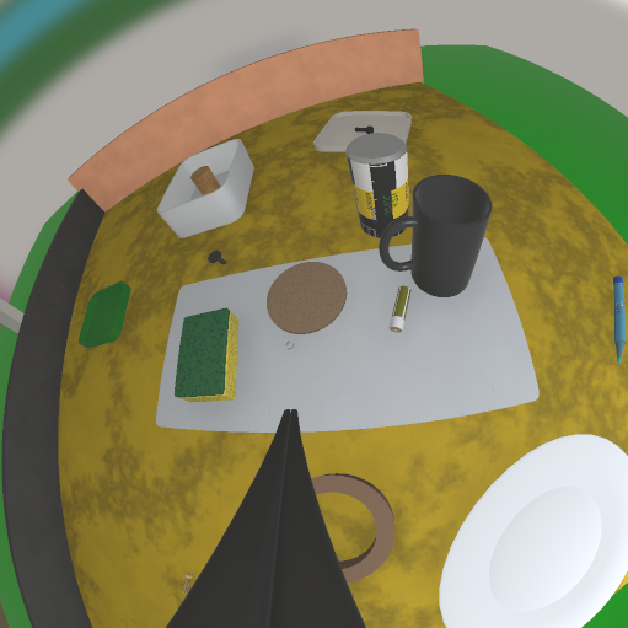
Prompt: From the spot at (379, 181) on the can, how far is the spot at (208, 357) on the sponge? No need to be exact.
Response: 0.26 meters

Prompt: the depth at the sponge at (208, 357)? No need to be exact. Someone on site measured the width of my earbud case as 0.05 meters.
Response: 0.3 meters

